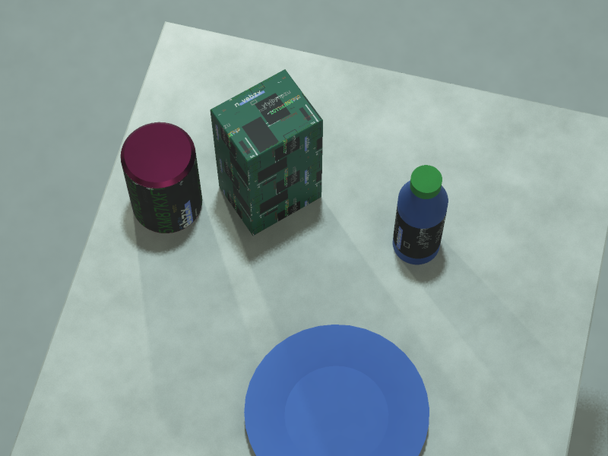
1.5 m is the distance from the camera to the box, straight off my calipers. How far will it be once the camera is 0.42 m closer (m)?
1.08 m.

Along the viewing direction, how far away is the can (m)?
1.55 m.

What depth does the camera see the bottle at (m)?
1.53 m.

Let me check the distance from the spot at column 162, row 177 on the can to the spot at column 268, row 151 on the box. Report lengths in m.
0.13 m.

